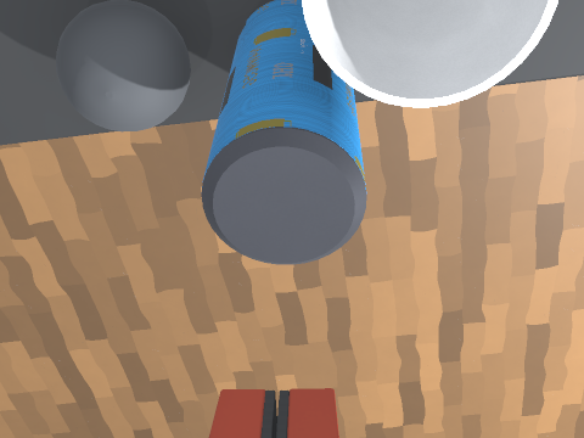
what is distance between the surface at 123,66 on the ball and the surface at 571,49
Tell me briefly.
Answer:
About 8 inches apart.
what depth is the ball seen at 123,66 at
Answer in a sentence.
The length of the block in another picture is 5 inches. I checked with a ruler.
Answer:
That's 10 inches.
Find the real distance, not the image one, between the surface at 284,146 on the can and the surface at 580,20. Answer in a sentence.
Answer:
The distance is about 8 inches.
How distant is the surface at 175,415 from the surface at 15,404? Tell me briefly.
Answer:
~14 inches
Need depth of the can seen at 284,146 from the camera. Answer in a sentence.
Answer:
The camera is 8 inches from the can seen at 284,146.
